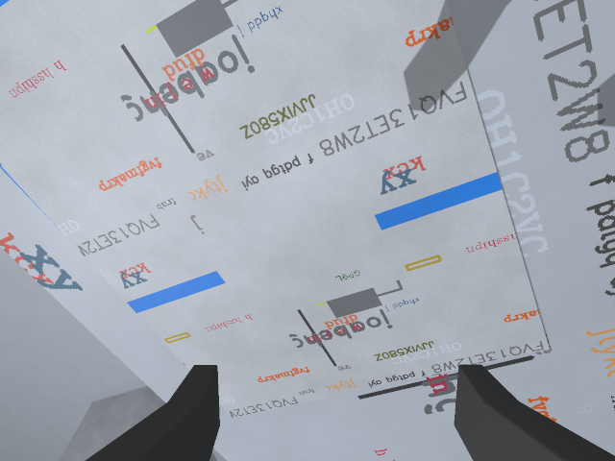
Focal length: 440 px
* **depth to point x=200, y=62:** 17.7 cm
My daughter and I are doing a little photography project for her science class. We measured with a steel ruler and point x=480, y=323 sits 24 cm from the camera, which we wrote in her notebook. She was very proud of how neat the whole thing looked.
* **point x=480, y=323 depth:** 24 cm
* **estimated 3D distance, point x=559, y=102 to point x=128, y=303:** 23.9 cm
